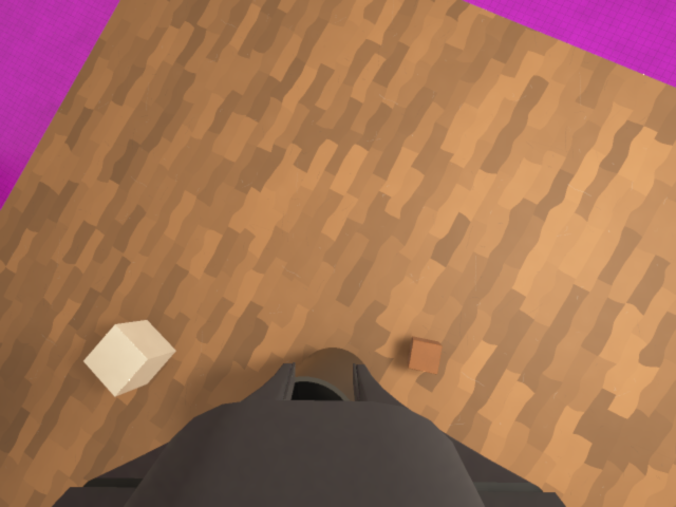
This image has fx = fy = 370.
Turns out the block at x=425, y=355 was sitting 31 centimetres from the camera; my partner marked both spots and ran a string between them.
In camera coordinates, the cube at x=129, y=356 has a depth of 32.6 centimetres.
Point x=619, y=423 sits 30.6 centimetres from the camera.
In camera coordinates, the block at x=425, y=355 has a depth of 31 centimetres.
